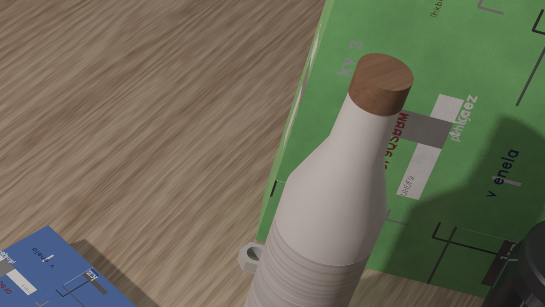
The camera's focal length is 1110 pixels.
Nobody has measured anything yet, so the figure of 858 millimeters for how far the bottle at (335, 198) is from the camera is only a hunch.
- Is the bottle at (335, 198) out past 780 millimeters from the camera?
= No
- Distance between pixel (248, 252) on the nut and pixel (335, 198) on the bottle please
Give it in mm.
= 181
